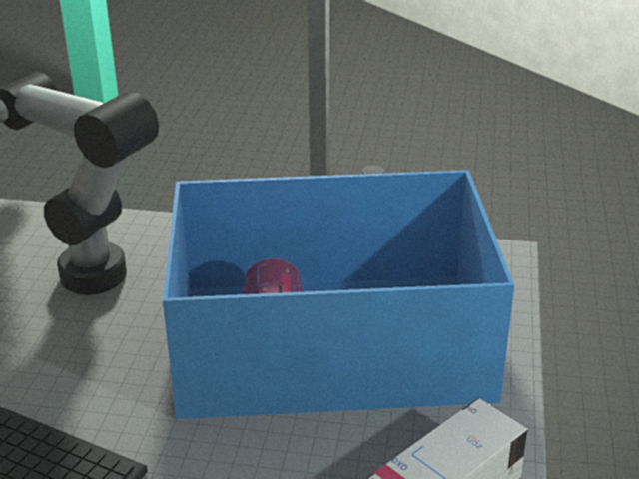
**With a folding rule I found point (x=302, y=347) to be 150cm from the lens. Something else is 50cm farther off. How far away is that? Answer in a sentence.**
That would be 200cm.

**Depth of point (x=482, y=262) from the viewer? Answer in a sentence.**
The depth is 164.7cm.

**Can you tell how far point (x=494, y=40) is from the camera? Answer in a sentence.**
The camera is 577.2cm from point (x=494, y=40).

